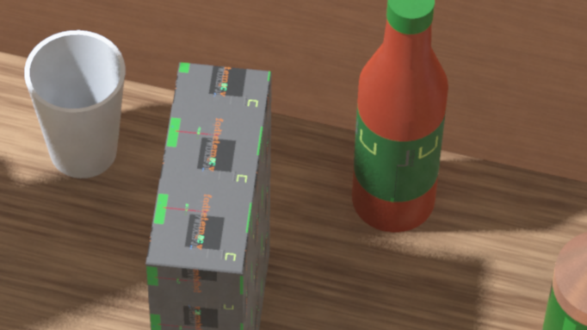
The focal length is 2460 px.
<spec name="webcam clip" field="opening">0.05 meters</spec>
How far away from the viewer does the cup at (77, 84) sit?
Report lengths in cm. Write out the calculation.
Real size: about 6.1 cm
Opposite edges: (33, 104), (121, 104)
Size in pixels = 121 - 33 = 88 px
Distance = focal length * real size / size in pixels = 2460 * 6.1 / 88 = 170.5 cm
